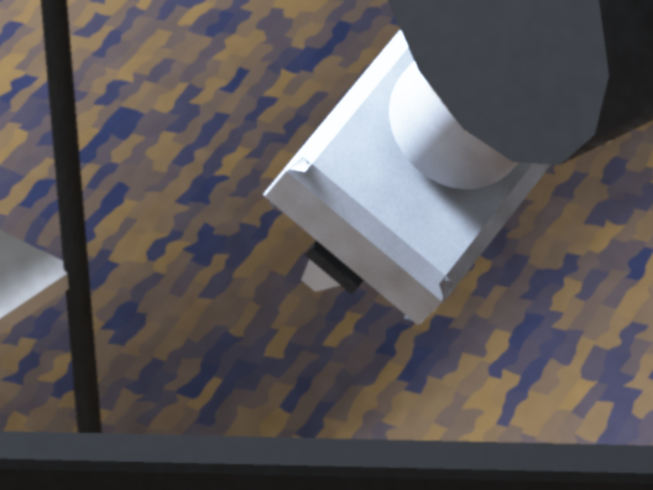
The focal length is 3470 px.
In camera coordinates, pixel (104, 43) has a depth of 3.1 meters.
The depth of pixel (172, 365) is 2.7 meters.
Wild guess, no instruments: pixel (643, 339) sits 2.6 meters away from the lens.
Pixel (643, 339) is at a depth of 2.7 meters.
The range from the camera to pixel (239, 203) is 2.9 meters.
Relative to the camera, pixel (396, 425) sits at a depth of 2.6 meters.
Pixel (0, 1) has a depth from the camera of 3.1 meters.
